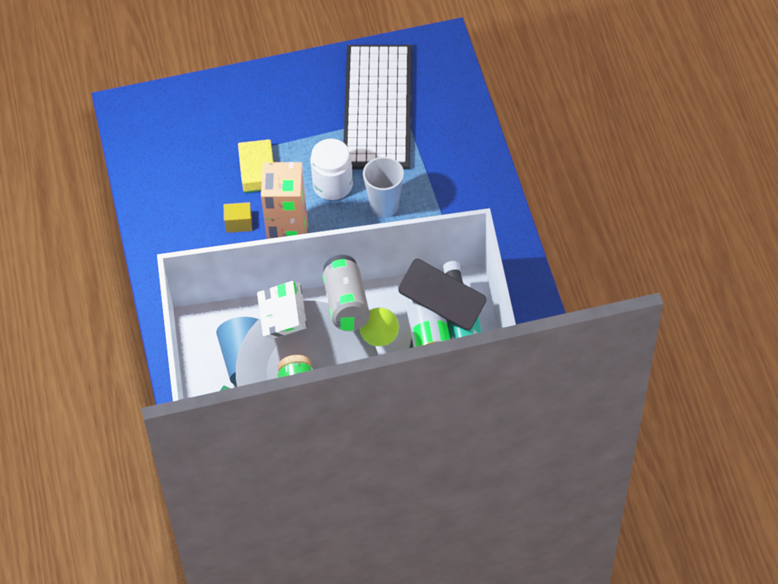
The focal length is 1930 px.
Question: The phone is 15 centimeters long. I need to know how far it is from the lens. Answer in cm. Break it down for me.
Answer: Real size ≈ 15.0 cm (your figure)
Endpoints: (405, 274), (478, 314)
Size in pixels = √((478 - 405)² + (314 - 274)²) = 83 px
Distance = focal length × real size / size in pixels = 1930 × 15.0 / 83 = 348.8 cm
